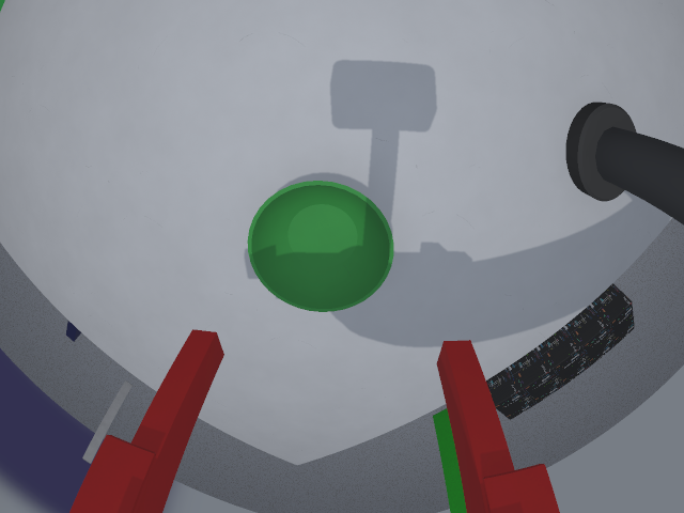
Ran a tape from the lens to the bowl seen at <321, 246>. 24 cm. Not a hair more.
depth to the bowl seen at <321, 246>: 24 cm
